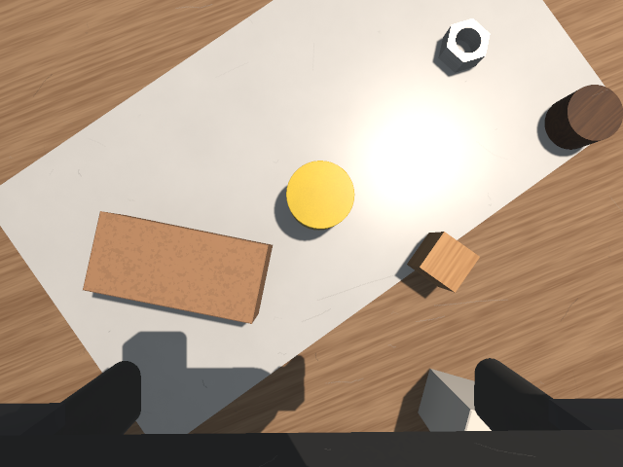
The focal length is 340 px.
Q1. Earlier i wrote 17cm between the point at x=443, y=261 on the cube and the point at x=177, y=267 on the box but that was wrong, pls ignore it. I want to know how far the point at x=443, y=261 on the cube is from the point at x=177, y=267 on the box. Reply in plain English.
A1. My estimate is 19.3cm.

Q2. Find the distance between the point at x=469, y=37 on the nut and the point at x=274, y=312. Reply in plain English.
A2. roughly 28cm

